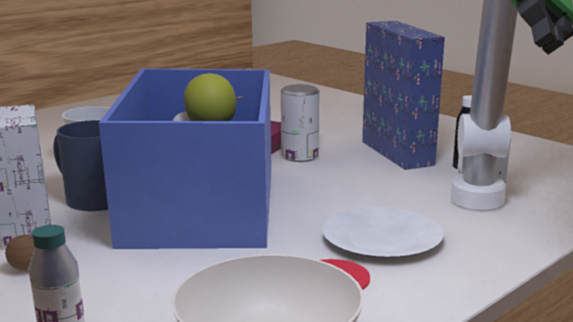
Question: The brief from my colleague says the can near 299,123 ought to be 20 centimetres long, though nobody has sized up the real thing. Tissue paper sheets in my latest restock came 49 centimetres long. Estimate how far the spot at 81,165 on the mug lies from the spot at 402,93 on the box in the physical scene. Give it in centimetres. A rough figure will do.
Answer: around 52 centimetres

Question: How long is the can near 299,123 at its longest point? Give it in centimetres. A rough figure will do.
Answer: around 13 centimetres

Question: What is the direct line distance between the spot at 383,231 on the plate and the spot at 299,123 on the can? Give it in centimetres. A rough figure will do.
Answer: around 33 centimetres

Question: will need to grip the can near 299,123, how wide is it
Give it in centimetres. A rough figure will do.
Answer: around 6 centimetres

